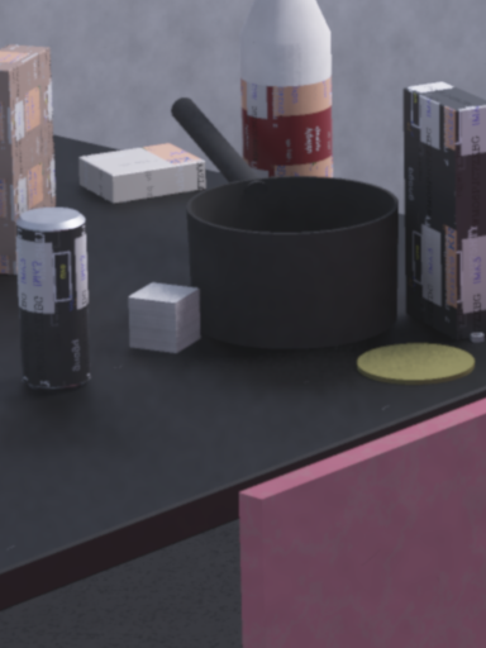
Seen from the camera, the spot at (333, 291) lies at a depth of 3.44 m.
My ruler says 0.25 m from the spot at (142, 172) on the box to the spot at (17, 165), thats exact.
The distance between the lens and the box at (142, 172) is 3.89 m.
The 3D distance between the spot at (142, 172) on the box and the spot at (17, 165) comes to 0.25 m.
